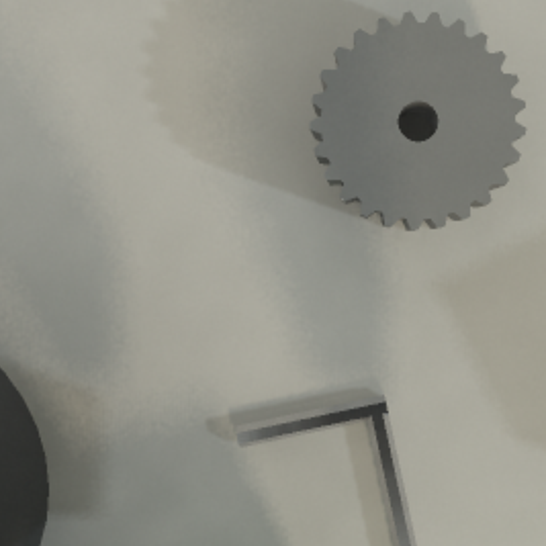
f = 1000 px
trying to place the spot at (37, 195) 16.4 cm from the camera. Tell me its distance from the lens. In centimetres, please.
About 19 cm

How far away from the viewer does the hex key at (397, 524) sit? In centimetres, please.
About 18.3 cm

